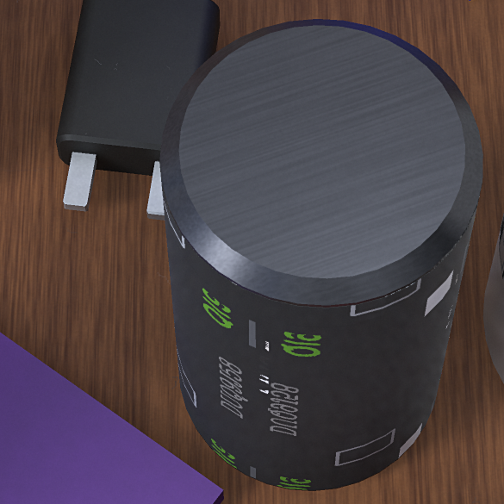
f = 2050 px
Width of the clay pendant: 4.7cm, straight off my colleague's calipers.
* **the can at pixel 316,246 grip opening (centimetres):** 6.5
